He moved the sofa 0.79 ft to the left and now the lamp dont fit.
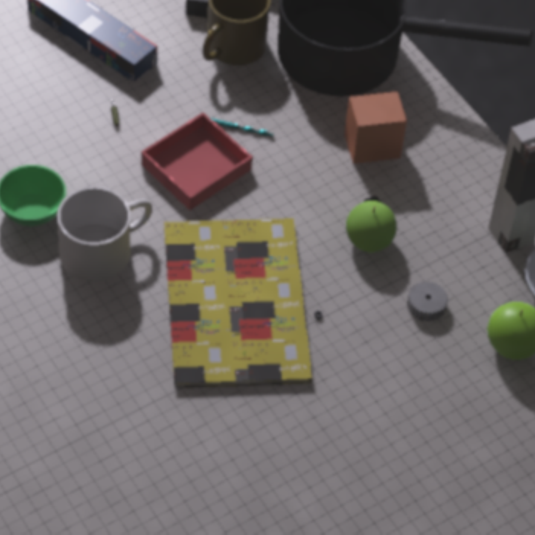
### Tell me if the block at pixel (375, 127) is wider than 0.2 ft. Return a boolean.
true

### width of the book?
about 0.5 ft

